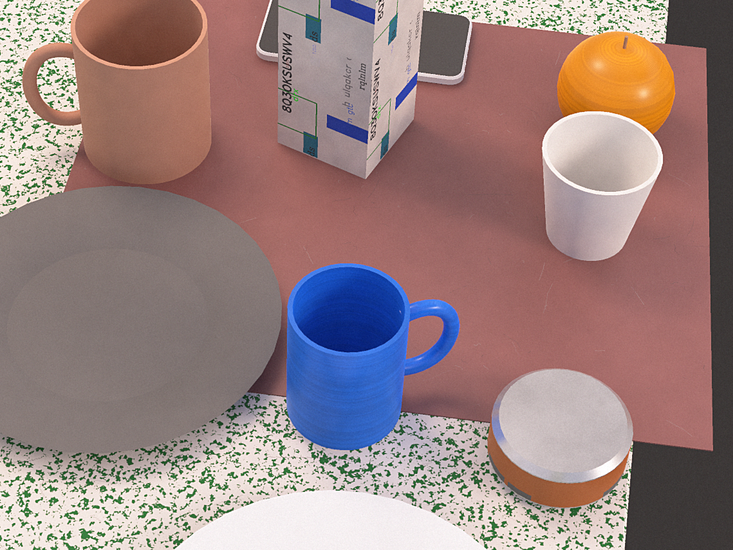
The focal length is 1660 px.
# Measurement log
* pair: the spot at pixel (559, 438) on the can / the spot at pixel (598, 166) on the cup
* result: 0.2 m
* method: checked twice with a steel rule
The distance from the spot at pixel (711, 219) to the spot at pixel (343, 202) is 1.2 m.
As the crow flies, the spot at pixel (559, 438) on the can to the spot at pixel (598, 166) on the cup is 0.2 m.
